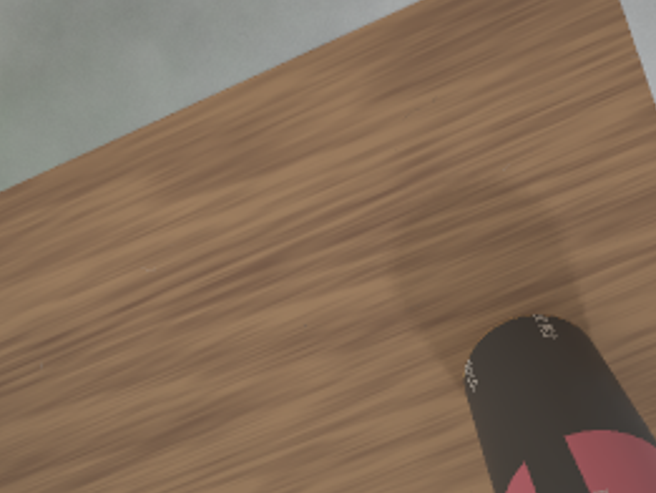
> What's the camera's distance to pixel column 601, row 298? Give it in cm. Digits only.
31.8
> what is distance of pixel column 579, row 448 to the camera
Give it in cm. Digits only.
23.5
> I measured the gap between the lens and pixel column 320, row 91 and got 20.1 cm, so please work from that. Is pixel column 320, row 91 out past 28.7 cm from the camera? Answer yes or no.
No.
